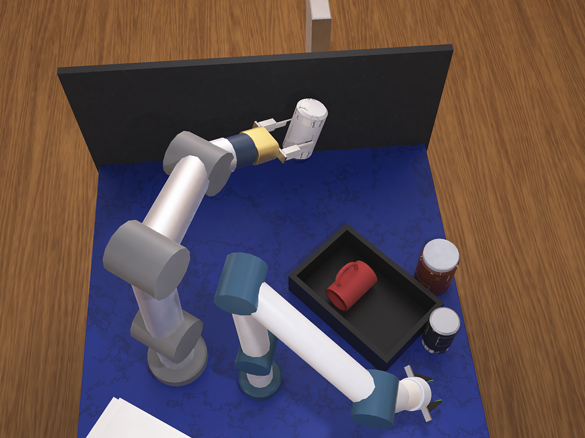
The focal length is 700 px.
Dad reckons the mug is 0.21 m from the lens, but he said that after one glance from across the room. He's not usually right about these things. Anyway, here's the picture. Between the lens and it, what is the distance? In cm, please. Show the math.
Real size: about 12.5 cm
Opposite edges: (331, 302), (368, 266)
Apparent size = sqrt((368 - 331)^2 + (302 - 266)^2) = 52 px
Depth = focal length * real size / apparent size = 700 * 12.5 / 52 = 168.3 cm
